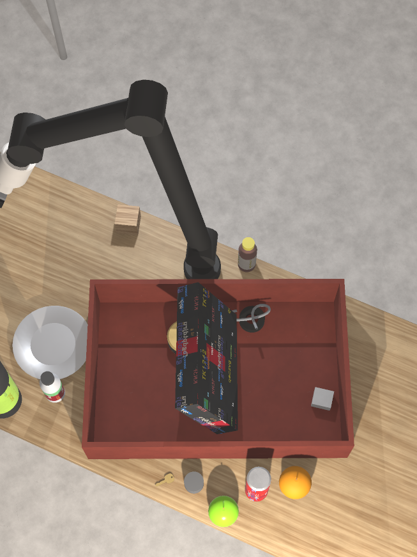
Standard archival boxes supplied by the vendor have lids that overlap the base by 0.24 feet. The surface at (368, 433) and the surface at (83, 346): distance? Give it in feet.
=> 2.3
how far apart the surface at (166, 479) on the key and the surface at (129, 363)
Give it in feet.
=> 1
